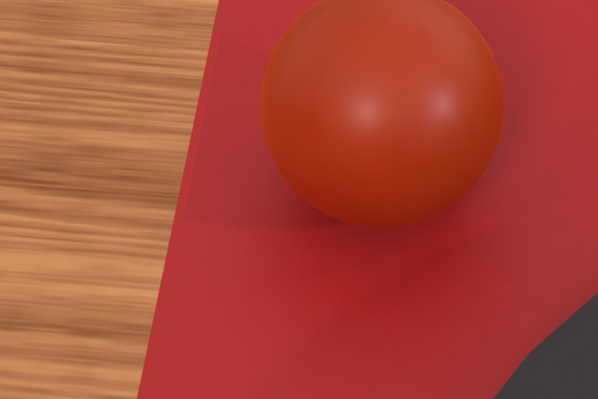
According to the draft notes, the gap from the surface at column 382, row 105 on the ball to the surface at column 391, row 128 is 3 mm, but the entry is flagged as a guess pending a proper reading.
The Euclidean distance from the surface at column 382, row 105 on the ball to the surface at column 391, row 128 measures 4 mm.
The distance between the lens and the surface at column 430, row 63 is 326 mm.
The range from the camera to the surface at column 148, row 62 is 1377 mm.
